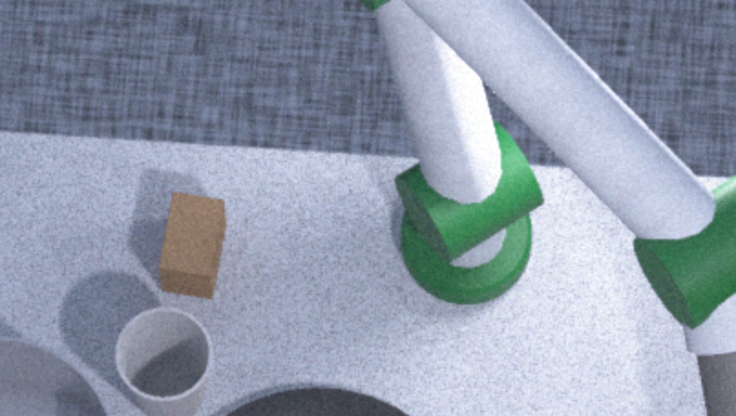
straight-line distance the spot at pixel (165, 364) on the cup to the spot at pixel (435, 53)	0.45 metres
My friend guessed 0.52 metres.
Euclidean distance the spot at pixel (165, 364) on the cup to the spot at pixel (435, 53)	0.45 metres
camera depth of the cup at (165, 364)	3.71 metres
